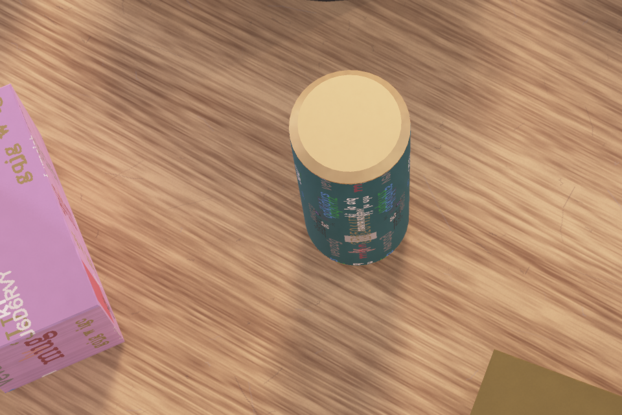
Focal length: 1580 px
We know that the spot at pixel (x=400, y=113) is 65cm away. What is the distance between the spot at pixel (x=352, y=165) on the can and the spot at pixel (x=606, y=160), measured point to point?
18.2cm
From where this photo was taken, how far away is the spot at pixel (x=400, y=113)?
65cm
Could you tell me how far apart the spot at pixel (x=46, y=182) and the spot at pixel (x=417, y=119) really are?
19cm
